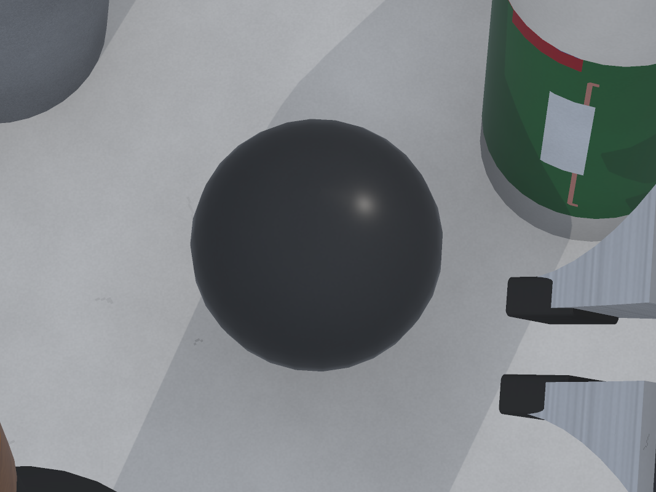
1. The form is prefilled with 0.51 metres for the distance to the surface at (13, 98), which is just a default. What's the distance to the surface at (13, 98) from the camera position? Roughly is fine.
It's about 0.68 metres away.
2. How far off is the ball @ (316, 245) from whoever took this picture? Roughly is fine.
It's about 0.61 metres away.
